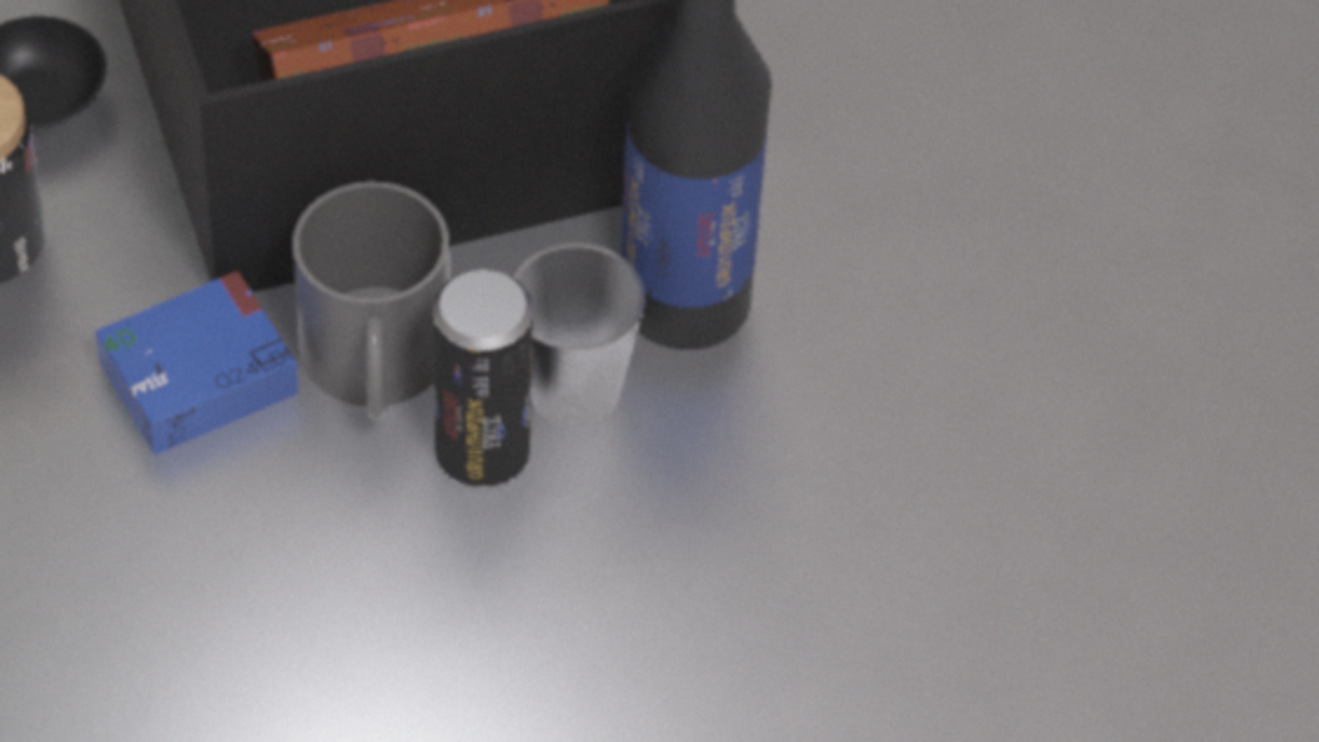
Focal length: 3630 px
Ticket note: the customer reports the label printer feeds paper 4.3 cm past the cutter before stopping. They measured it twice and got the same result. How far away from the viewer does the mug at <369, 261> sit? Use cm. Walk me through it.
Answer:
Physical size ~ 7.5 cm
Edge pixels: (296, 301), (433, 301)
Size in pixels = 433 - 296 = 137 px
Distance from the camera = focal length * physical size / size in pixels = 3630 * 7.5 / 137 = 198.7 cm
